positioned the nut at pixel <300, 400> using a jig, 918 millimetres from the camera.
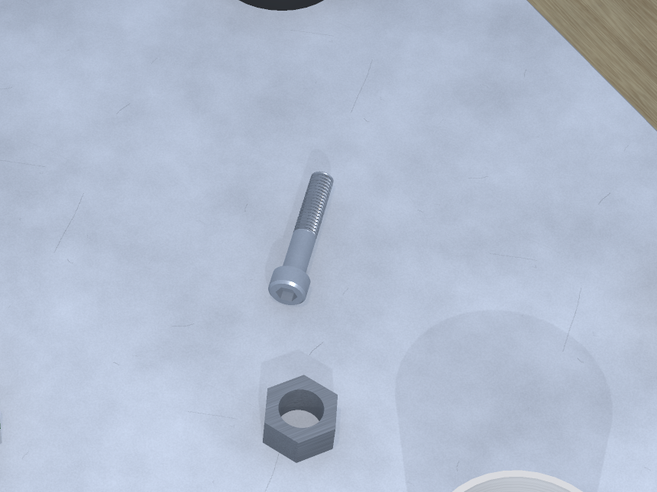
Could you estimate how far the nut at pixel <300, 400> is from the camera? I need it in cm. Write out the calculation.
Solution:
Distance = 91.8 cm (your figure)
There's nothing to calculate: the depth is 91.8 cm.
